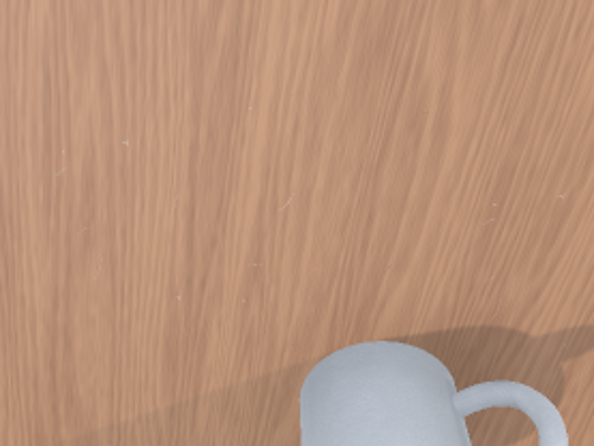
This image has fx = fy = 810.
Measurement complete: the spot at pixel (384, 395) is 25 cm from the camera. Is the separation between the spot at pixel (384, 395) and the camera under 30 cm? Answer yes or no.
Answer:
yes
